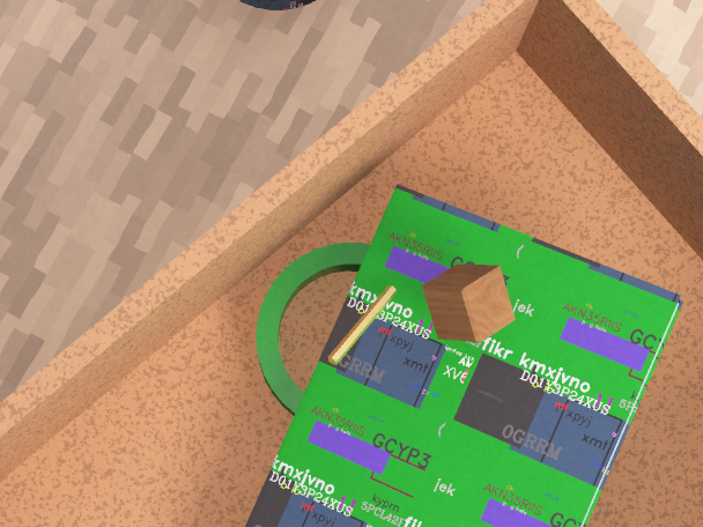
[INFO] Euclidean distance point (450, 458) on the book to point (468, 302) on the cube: 3 in
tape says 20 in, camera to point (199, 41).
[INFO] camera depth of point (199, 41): 20 in
